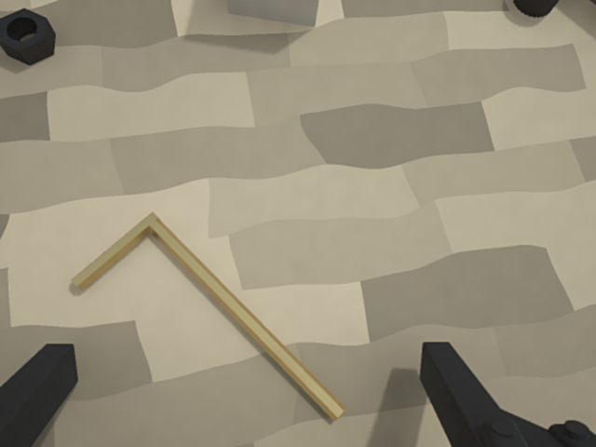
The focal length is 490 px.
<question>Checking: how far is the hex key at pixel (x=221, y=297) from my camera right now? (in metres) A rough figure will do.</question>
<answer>0.15</answer>
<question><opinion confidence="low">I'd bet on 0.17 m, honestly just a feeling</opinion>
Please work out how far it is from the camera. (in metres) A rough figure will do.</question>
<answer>0.15</answer>
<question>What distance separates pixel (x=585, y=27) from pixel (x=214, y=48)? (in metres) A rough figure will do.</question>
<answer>0.15</answer>
